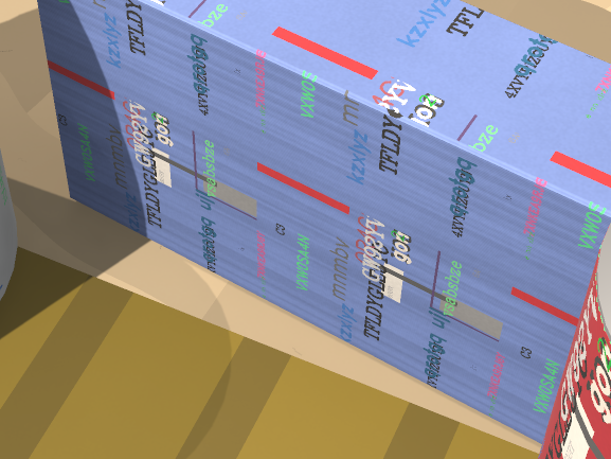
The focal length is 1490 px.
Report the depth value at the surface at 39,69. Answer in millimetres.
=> 406
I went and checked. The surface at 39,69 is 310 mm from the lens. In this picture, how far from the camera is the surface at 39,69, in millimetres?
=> 310
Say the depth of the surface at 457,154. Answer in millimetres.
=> 214
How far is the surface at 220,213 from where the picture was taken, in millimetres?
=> 262
